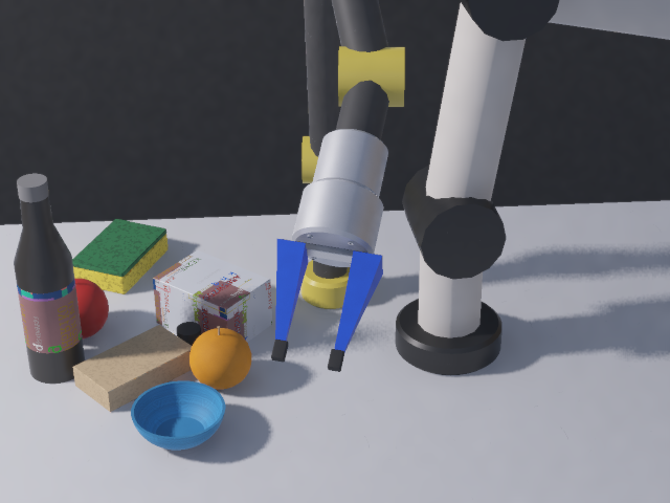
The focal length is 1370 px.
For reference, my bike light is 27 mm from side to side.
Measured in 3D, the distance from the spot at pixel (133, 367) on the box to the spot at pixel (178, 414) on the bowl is 78 mm.
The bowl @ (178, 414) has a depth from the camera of 1418 mm.
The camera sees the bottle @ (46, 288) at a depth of 1414 mm.
